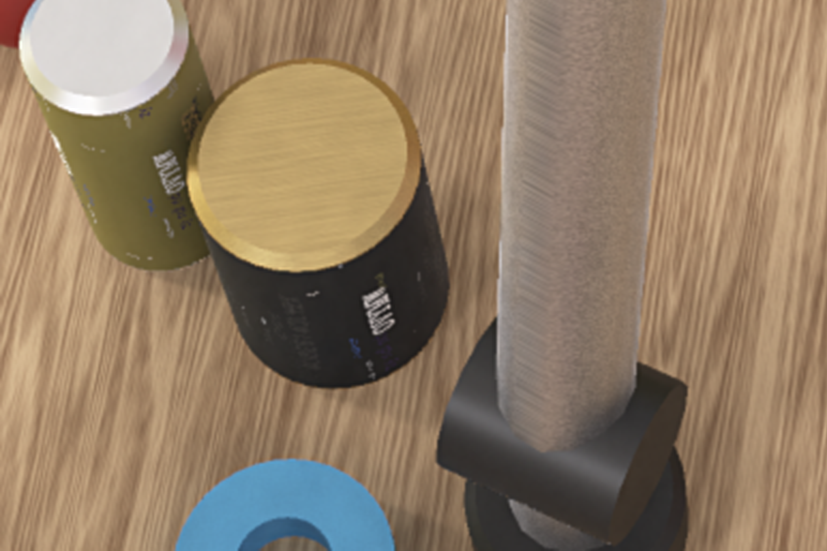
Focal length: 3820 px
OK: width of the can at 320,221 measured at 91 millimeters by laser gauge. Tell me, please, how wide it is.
91 millimeters
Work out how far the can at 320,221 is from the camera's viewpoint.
1528 millimeters
